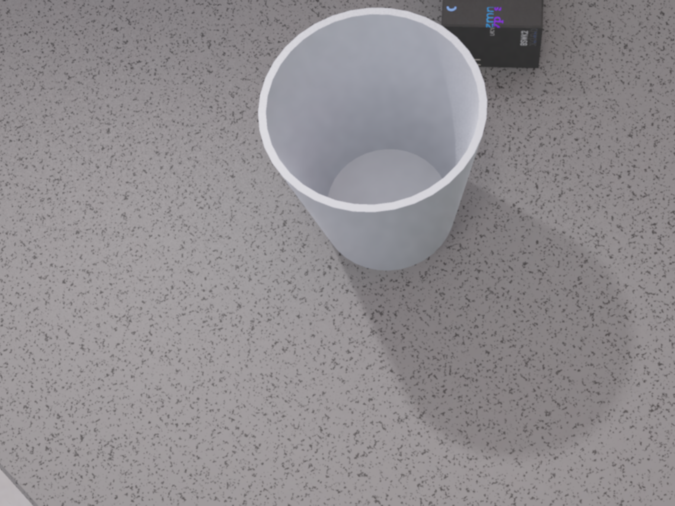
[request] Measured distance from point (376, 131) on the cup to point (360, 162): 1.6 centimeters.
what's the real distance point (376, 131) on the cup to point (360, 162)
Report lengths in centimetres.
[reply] 1.6
